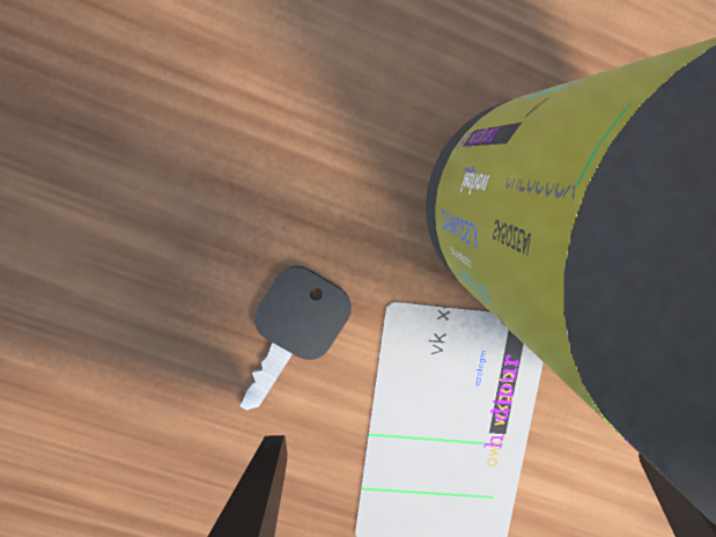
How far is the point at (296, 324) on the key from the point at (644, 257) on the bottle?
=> 4.8 inches.
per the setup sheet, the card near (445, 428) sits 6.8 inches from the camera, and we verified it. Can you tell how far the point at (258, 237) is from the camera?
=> 6.2 inches.
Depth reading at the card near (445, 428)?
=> 6.8 inches.
